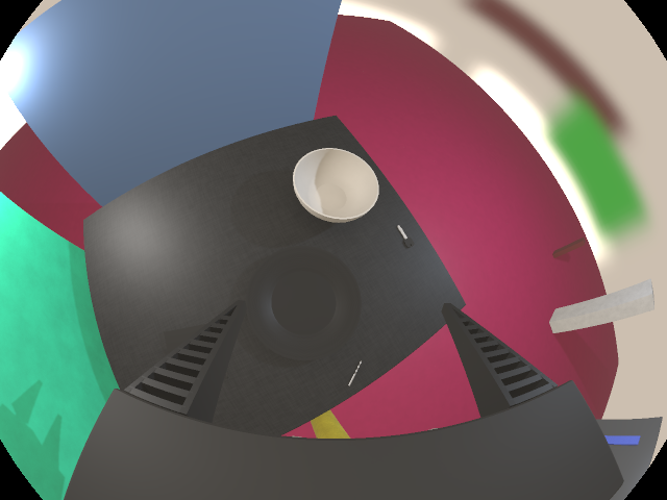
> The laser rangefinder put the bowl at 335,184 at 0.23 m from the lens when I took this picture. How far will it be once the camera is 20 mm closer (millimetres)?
210
